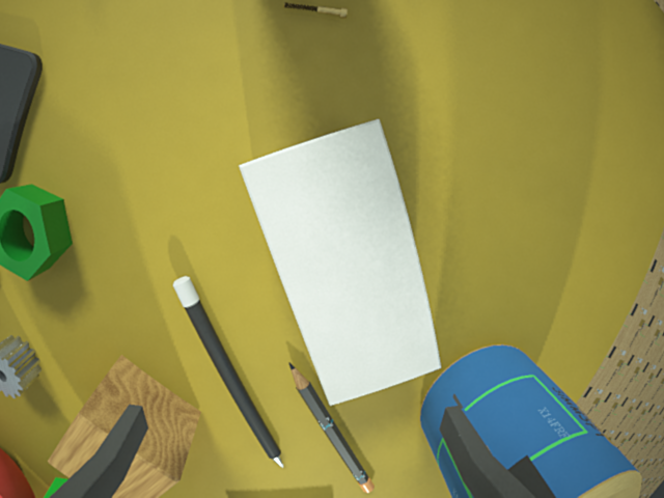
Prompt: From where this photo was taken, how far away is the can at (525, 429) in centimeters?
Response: 12.1

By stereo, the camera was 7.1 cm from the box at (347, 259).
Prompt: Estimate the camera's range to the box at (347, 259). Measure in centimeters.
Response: 7.1

